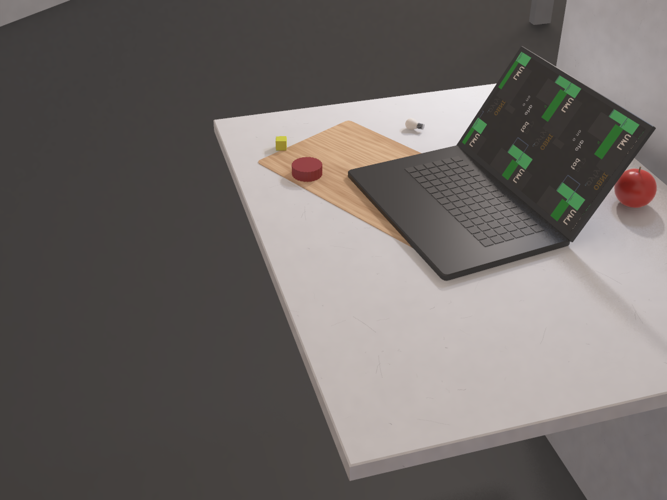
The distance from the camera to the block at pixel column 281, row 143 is 1.59 metres.
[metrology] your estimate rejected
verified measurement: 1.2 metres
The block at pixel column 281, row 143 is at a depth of 1.2 metres.
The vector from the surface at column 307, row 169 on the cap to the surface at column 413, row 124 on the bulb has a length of 0.2 metres.
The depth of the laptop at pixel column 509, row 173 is 1.11 metres.
